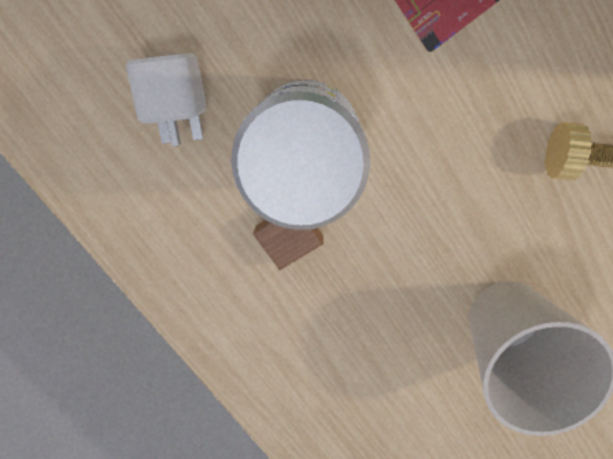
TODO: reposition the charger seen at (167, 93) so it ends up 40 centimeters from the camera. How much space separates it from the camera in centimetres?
Its depth is about 35.2 centimeters.
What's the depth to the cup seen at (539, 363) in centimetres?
Looks like 41.5 centimeters.
